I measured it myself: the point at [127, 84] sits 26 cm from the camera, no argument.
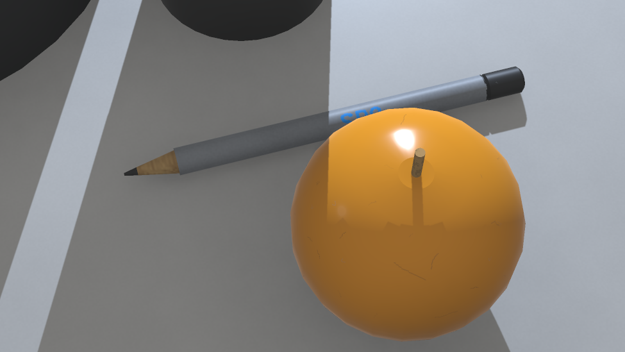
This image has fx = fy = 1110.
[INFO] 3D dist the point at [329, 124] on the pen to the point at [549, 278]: 6 cm
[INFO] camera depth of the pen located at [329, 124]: 25 cm
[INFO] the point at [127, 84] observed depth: 26 cm
